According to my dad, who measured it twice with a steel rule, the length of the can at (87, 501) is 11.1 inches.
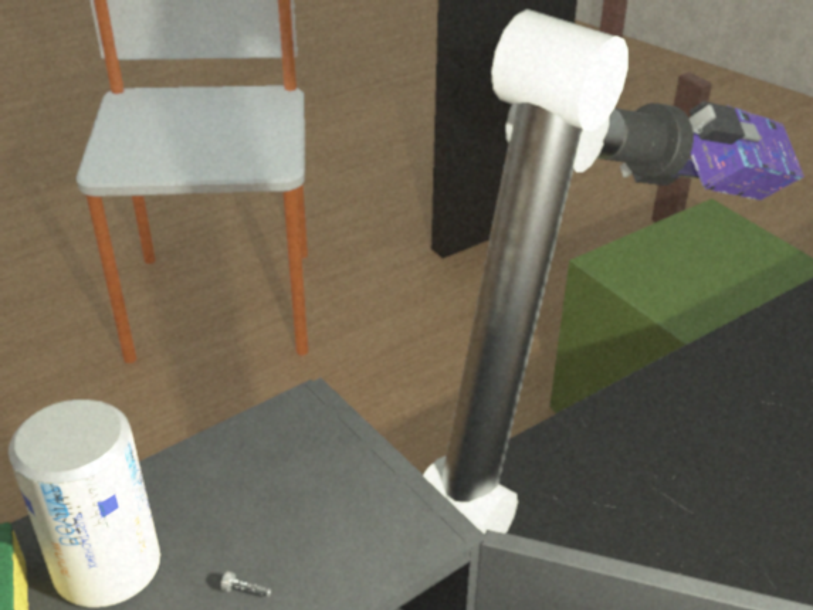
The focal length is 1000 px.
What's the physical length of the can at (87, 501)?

11.1 inches

